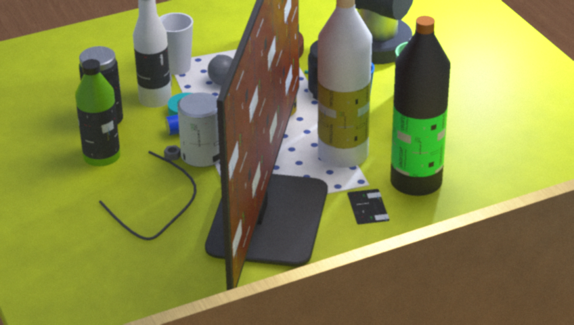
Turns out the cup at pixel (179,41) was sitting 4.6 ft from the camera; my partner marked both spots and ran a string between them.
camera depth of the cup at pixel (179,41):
4.6 ft
